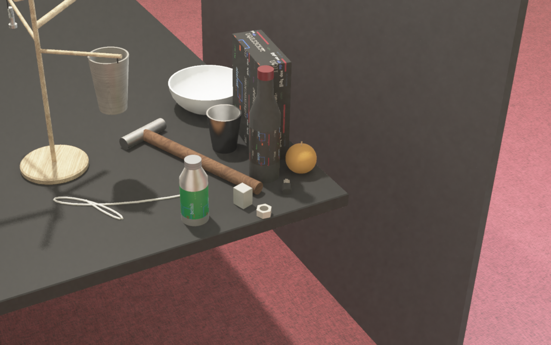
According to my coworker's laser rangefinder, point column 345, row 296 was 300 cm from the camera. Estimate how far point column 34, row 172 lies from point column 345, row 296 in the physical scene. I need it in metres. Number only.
1.39
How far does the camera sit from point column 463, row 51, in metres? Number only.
2.1
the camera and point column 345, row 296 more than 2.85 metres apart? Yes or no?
Yes.
